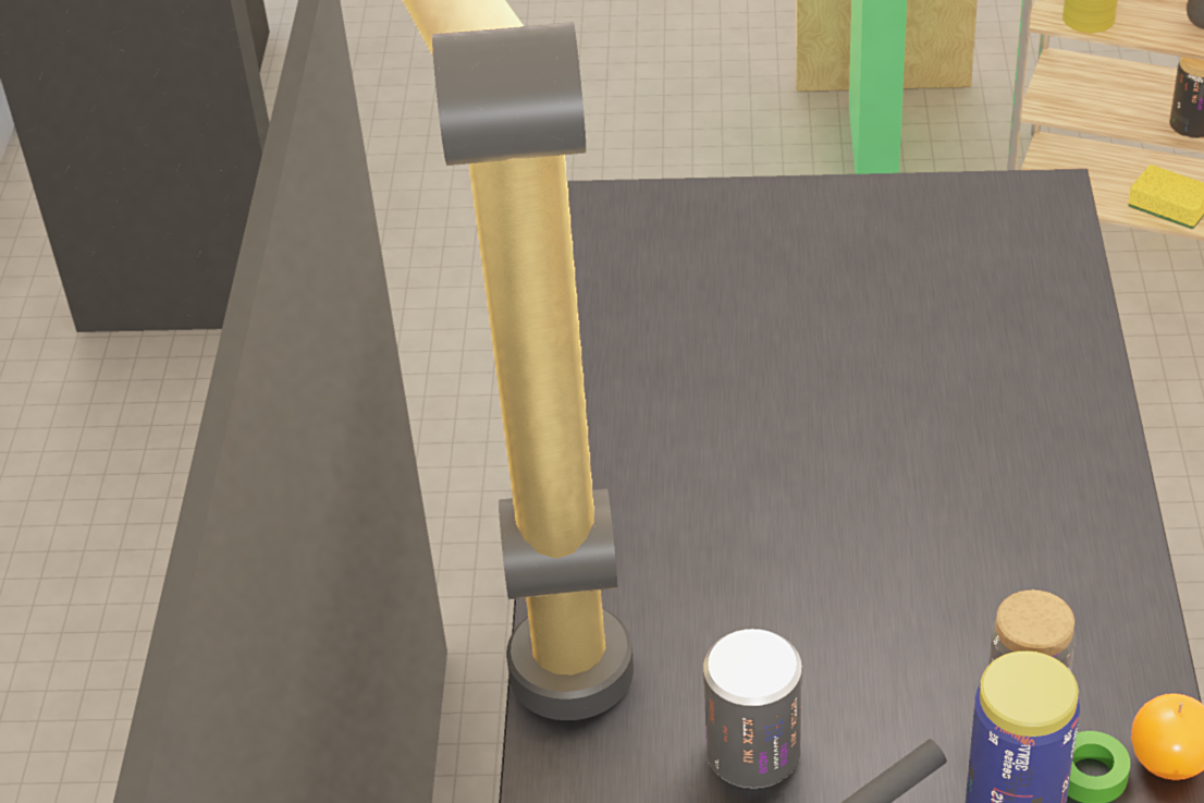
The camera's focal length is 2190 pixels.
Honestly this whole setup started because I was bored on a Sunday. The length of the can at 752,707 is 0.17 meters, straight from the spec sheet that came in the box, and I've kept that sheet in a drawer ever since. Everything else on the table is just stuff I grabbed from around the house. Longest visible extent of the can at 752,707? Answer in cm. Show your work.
True size ≈ 17.0 cm (as stated)
There's nothing to calculate: the length is 17.0 cm.
